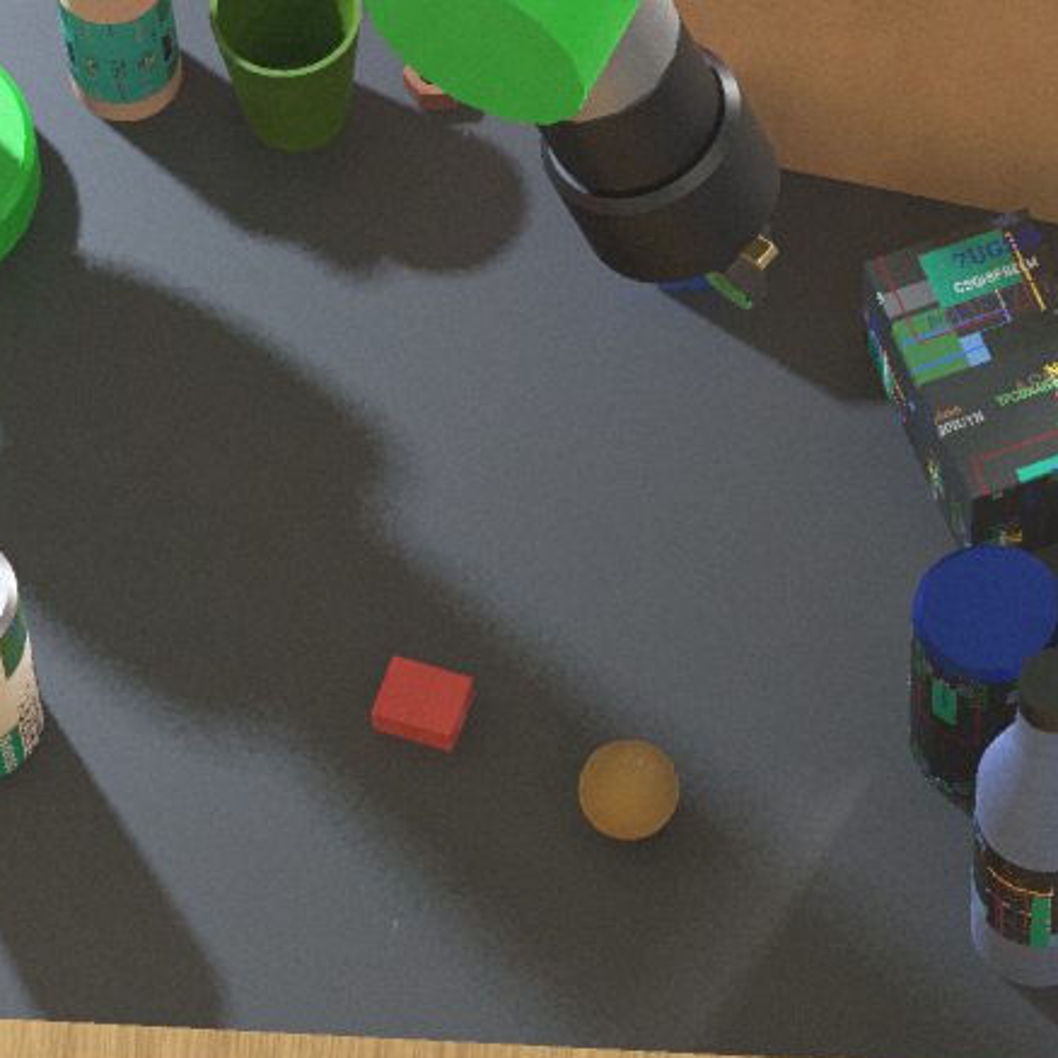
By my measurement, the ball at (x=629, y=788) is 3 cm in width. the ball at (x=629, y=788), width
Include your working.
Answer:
Physical span = 3.0 cm (from the question)
There's nothing to calculate: the width is 3.0 cm.
